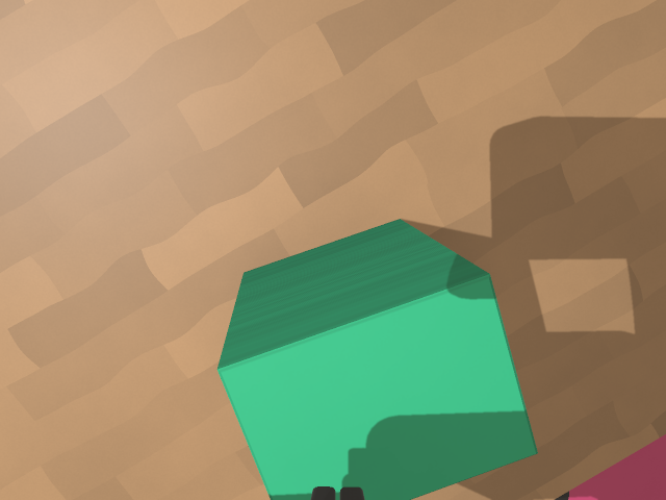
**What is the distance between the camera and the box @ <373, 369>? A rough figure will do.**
Roughly 0.12 meters.

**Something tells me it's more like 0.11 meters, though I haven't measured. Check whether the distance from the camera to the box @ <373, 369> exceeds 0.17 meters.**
no

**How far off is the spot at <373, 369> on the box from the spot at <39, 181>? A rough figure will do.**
0.15 meters or so.

